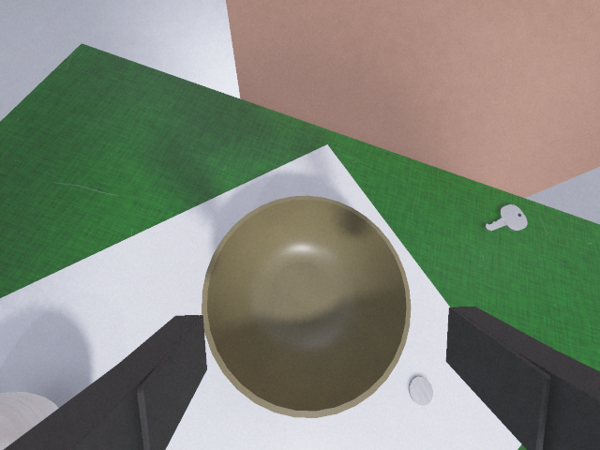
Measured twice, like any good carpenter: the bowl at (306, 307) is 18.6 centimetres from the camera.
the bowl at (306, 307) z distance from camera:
18.6 centimetres
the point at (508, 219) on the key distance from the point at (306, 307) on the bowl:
23.4 centimetres
